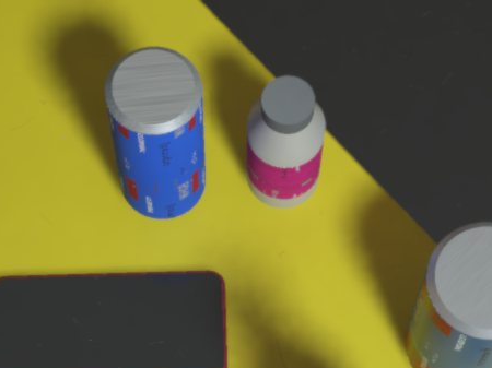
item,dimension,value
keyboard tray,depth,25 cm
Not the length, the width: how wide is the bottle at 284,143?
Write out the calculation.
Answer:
Distance from the camera ≈ 93.9 cm
Edge pixels: (248, 141), (323, 143)
Size in the image = √((323 - 248)² + (143 - 141)²) = 75 px
Focal length ≈ 1630 px
Actual size = distance from the camera · size in the image / focal length = 93.9 · 75 / 1630 = 4.3 cm
